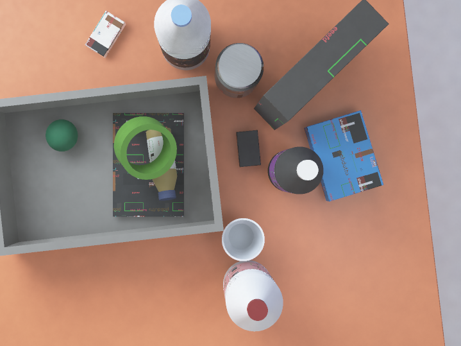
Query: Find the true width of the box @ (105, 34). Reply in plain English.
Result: I'd estimate 4 cm.
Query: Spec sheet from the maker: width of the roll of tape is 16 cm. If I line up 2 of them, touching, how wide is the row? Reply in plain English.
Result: That would be 32 cm.
